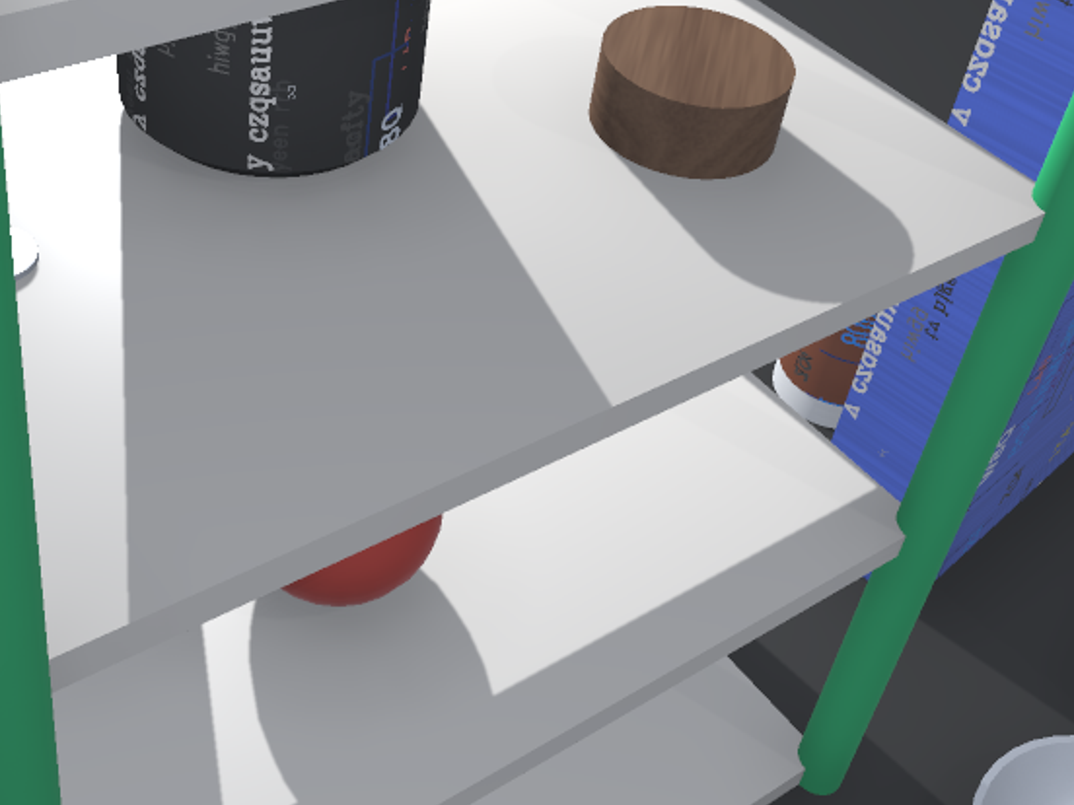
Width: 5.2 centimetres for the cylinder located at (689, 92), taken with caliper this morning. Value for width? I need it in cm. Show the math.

True size ≈ 5.2 cm (your figure)
Answer: 5.2 cm
